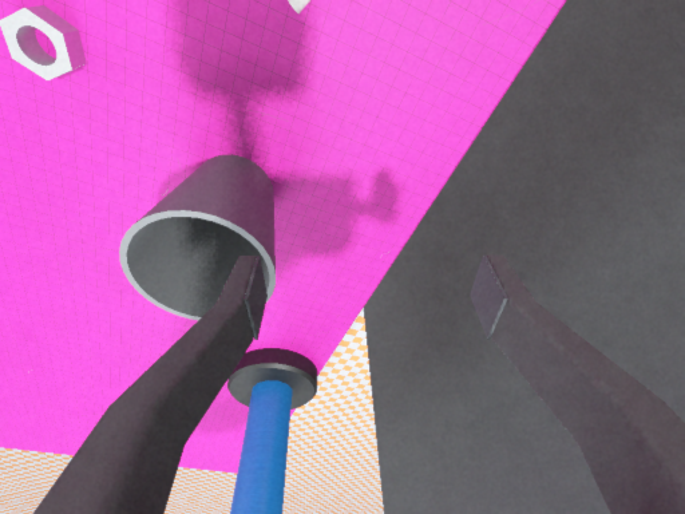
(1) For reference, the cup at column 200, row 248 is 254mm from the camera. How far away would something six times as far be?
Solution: 1524mm
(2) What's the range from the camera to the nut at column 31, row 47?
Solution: 201mm
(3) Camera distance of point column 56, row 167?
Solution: 256mm
